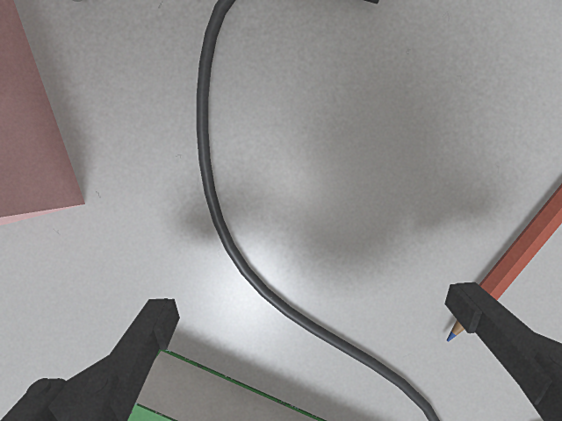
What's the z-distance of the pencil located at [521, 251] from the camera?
Looks like 12.9 cm.

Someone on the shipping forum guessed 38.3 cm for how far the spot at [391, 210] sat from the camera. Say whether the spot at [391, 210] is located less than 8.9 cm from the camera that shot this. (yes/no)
No.

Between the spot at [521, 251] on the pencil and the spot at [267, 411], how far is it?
Estimated: 15.5 cm.

